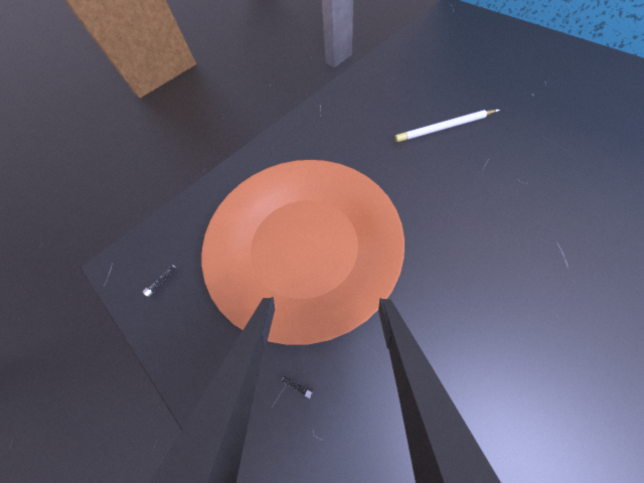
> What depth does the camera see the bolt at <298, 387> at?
~219 mm
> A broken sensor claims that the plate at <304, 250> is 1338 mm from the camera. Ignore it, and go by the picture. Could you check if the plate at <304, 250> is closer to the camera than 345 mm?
yes
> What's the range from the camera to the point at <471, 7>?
~454 mm
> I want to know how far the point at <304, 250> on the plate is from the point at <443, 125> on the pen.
~233 mm
